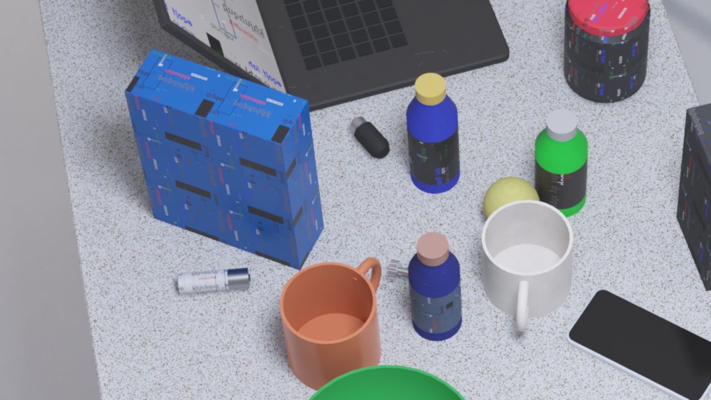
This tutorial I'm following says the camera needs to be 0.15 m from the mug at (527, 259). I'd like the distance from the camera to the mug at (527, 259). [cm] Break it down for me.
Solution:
True span ≈ 8.6 cm
Edge pixels: (482, 265), (571, 265)
Span in the image = 571 - 482 = 89 px
Focal length ≈ 2290 px
Distance from the camera = focal length · true span / span in the image = 2290 · 8.6 / 89 = 221.3 cm
